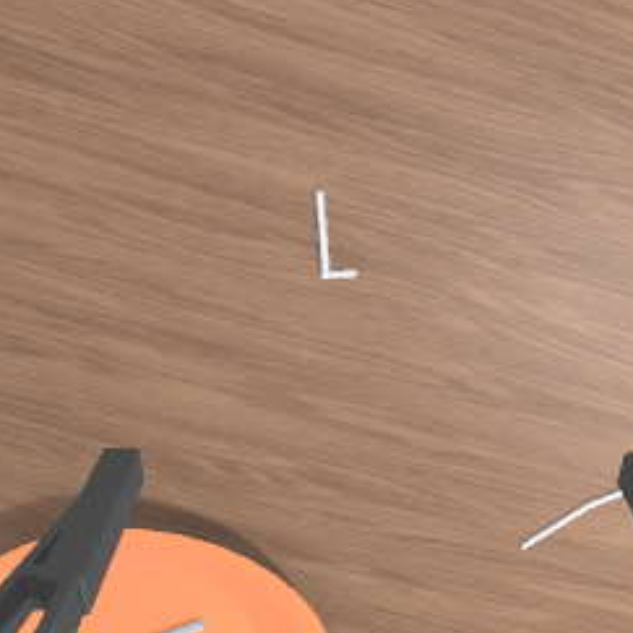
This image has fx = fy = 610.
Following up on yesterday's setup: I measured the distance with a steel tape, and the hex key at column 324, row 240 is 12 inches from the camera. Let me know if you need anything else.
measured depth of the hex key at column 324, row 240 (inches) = 12
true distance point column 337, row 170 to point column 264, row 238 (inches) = 2
